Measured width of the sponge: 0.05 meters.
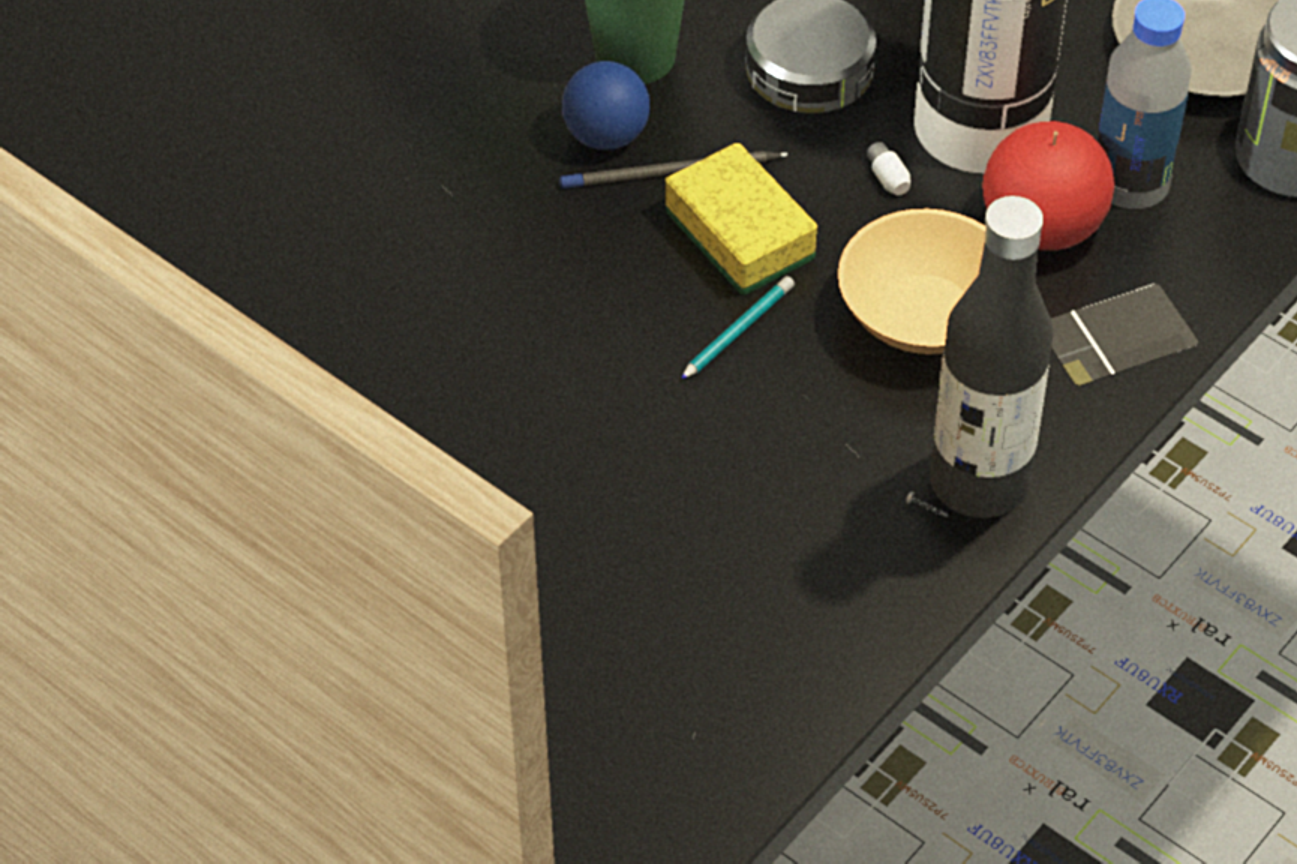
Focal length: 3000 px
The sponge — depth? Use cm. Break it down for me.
Real size = 5.0 cm (your figure)
Endpoints: (704, 251), (777, 184)
Apparent size = √((777 - 704)² + (251 - 184)²) = 99 px
Distance from the camera = focal length · real size / apparent size = 3000 · 5.0 / 99 = 151.5 cm
